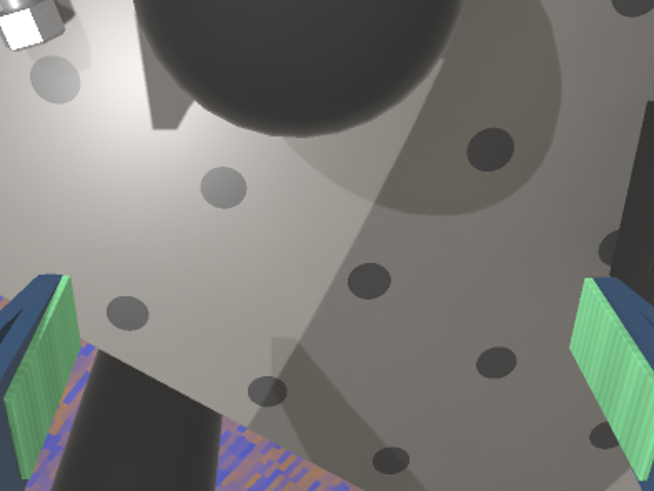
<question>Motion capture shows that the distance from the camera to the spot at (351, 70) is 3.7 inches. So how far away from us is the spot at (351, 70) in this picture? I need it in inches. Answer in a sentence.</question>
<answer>Measured from the camera, the spot at (351, 70) is 3.7 inches away.</answer>
